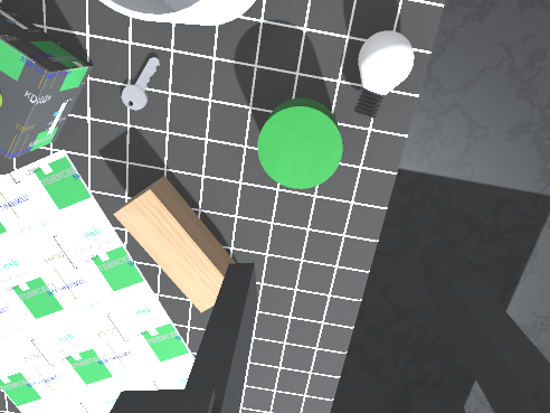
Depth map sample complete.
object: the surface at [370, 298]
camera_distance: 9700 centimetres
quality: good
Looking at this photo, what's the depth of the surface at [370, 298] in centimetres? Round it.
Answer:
9700 centimetres can't be right. It looks like about 132 centimetres.
